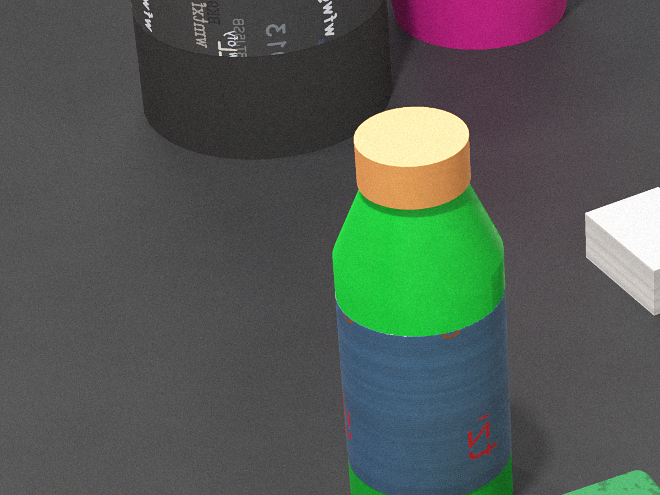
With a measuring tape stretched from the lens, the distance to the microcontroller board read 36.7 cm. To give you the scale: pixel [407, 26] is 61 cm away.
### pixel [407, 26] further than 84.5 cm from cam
nope

